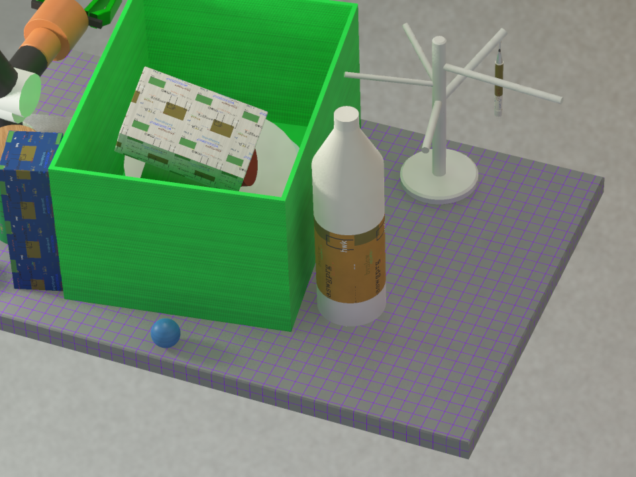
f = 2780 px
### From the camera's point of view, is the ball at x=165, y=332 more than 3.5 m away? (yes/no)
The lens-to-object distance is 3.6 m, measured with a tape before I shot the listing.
yes

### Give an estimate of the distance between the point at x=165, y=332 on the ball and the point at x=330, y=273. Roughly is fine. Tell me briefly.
I get 0.2 m.

